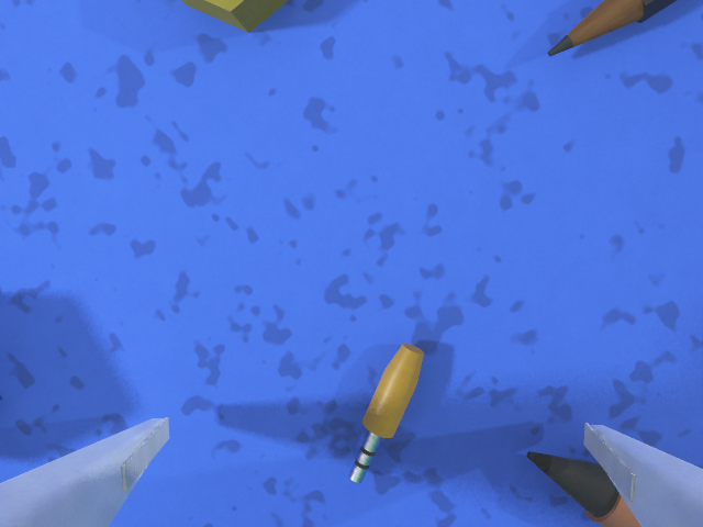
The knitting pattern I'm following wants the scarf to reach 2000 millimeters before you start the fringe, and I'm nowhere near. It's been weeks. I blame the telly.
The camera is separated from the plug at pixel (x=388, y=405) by 112 millimeters.
